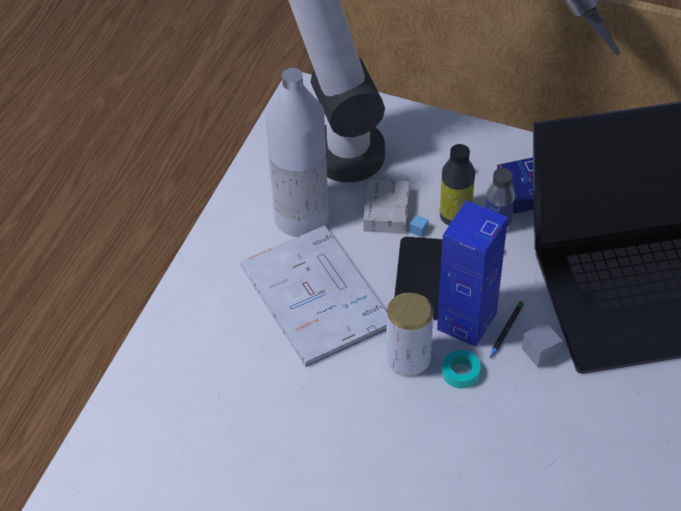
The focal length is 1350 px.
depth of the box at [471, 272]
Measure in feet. ~6.2 ft
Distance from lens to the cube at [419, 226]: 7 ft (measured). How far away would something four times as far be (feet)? 28 ft
